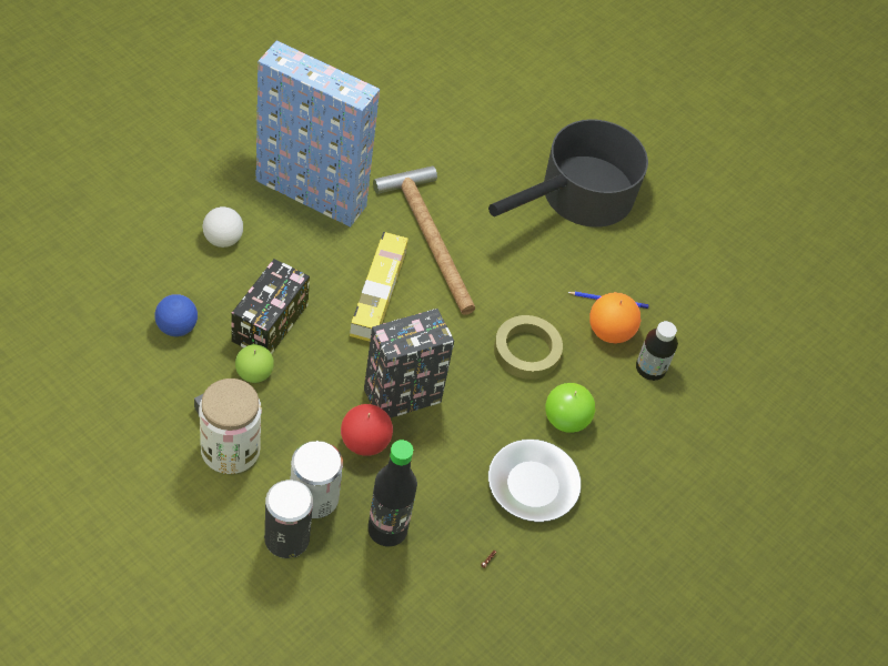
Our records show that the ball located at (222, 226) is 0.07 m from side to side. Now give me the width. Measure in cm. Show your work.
Actual span ≈ 7.0 cm (given)
Answer: 7.0 cm
